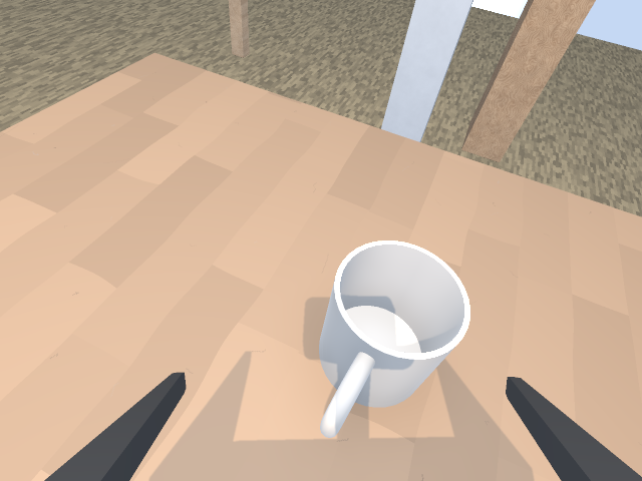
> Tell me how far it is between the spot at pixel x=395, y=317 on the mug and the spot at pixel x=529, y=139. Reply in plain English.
About 2377 millimeters, straight-line.
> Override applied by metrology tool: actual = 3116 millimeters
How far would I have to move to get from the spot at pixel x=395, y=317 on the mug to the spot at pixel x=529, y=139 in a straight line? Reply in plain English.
You said it's 3116 millimeters.
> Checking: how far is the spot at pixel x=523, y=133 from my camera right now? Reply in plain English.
That's 2959 millimeters.
